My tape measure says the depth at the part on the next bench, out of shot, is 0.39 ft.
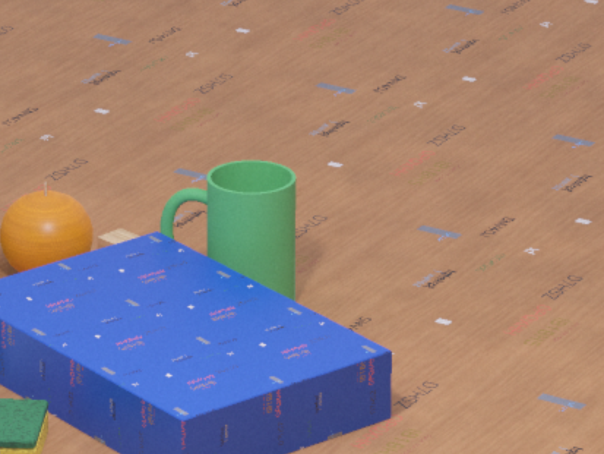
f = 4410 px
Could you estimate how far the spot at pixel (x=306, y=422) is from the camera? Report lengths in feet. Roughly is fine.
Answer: I'd say 10 ft.
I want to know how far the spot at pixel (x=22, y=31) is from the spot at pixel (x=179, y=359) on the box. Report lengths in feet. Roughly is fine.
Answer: Approximately 3 ft.
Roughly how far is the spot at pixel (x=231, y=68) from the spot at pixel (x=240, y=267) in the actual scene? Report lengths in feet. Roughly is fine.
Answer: 2 ft or so.
